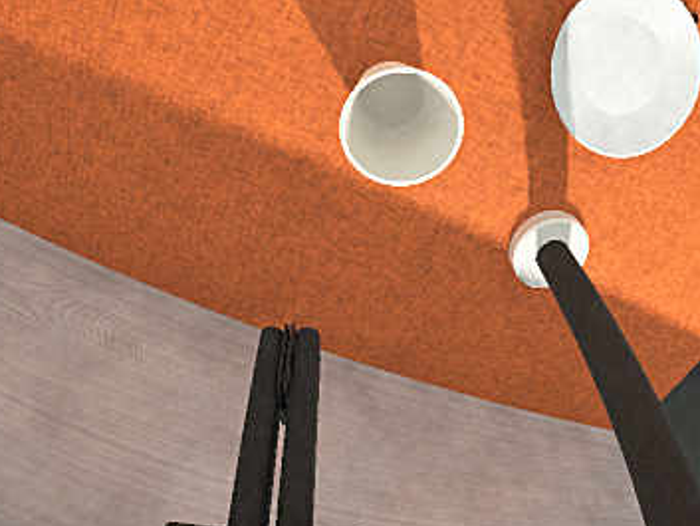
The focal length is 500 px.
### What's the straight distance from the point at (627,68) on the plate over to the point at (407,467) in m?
0.47 meters

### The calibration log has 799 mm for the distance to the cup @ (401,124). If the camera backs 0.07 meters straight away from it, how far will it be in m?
0.869 meters

